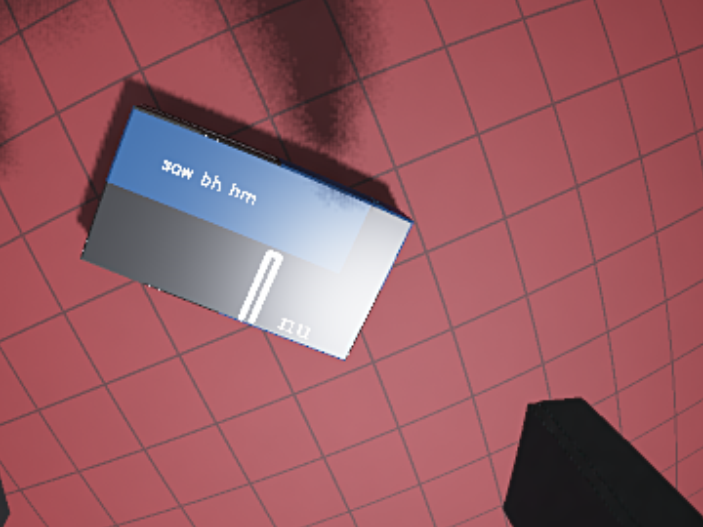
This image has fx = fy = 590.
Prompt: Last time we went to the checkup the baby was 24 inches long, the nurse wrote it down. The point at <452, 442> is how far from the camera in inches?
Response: 9 inches.

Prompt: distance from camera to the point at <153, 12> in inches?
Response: 6.6 inches.

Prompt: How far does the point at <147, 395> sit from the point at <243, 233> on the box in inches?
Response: 3.1 inches.

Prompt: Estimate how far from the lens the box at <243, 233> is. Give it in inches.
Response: 6.7 inches.

